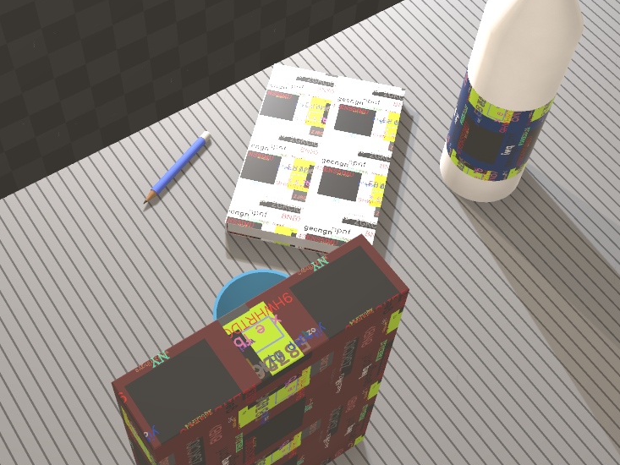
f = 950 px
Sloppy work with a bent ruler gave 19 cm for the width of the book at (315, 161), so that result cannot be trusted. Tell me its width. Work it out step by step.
Distance from the camera ≈ 102.4 cm
Edges: (248, 146), (386, 175)
Span in pixels = √((386 − 248)² + (175 − 146)²) = 141 px
True span = distance from the camera × span in pixels / focal length = 102.4 × 141 / 950 = 15.2 cm
